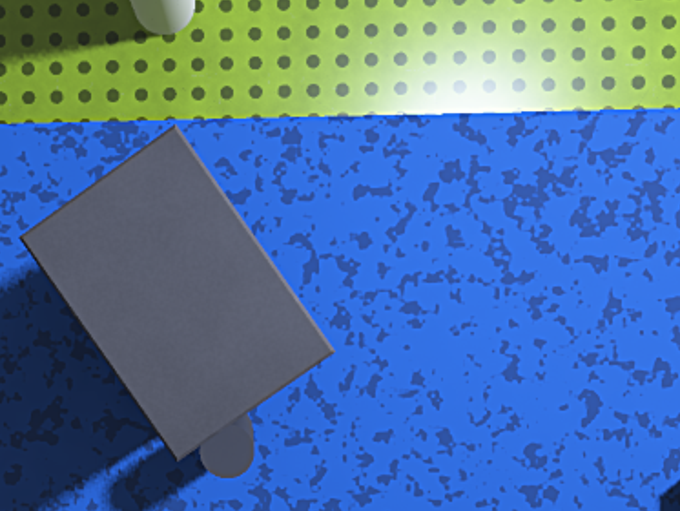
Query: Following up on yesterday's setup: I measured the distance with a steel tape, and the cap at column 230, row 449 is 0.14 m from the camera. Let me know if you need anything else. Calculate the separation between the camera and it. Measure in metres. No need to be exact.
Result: 0.14
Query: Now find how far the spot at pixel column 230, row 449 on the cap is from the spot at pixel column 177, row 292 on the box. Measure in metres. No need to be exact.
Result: 0.04
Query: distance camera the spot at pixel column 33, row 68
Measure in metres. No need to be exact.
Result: 0.76
